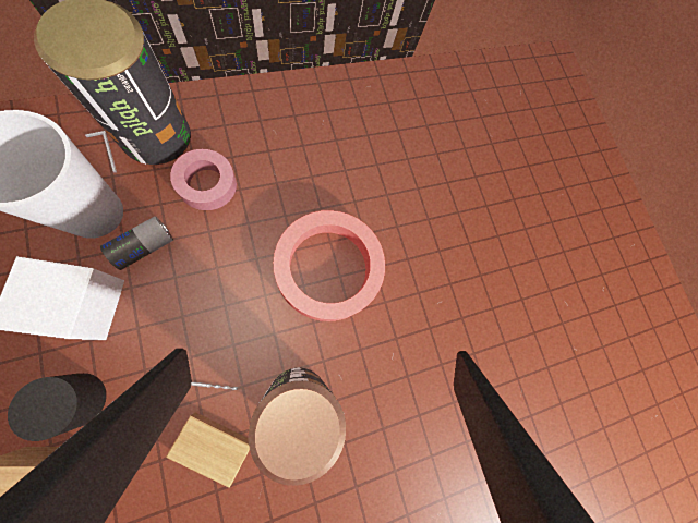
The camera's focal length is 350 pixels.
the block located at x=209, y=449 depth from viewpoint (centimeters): 28
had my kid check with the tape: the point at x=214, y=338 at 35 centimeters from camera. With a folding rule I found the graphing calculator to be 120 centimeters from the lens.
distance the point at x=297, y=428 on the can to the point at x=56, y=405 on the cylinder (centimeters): 21
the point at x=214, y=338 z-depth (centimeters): 35
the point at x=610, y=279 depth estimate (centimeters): 43
